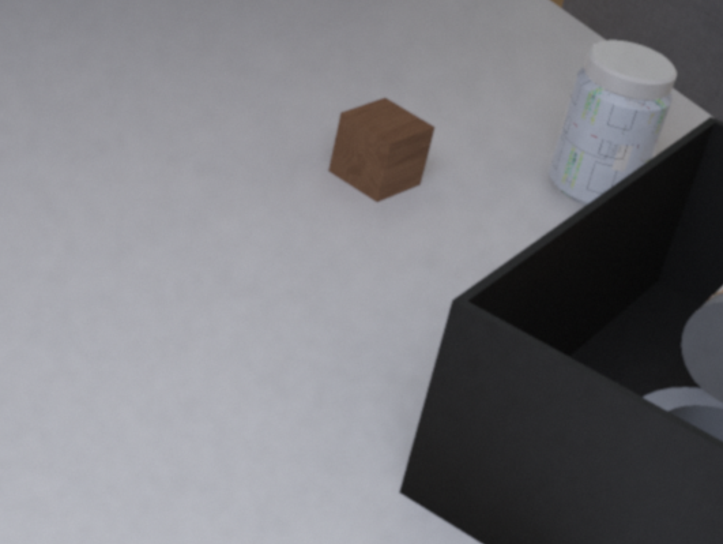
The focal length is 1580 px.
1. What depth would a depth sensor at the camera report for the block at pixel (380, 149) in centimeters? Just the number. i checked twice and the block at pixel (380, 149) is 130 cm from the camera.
130
